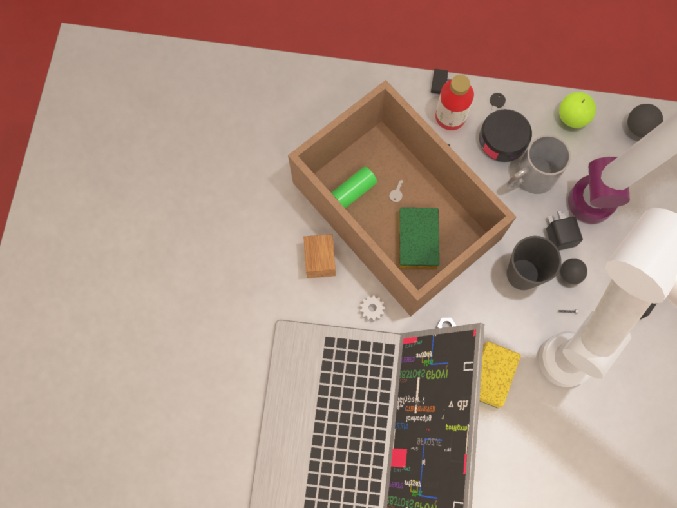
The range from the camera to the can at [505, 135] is 1270 mm.
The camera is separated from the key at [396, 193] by 1274 mm.
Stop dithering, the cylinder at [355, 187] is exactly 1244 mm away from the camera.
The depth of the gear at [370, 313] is 1209 mm.
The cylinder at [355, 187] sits 1244 mm from the camera.
